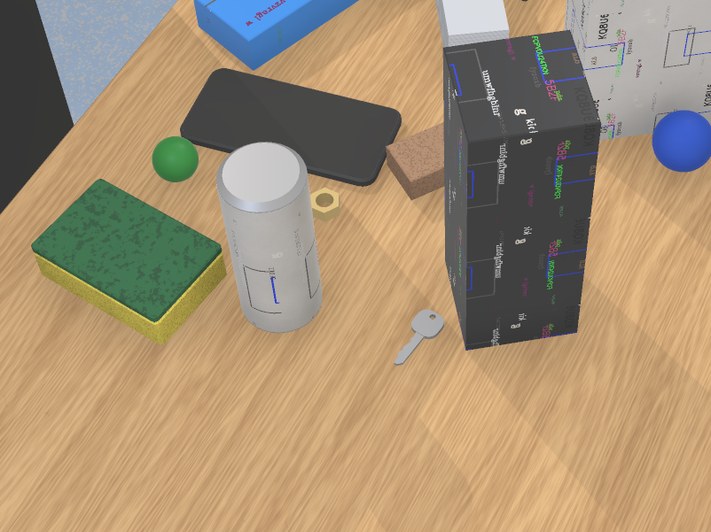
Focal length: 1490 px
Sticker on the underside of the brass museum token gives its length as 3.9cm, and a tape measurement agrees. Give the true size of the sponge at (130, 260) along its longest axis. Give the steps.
Depth ≈ 96.7 cm
Opposite edges: (59, 217), (201, 301)
Size in pixels = √((201 − 59)² + (301 − 217)²) = 165 px
Physical size = depth × size in pixels ÷ focal length = 96.7 × 165 ÷ 1490 = 10.7 cm
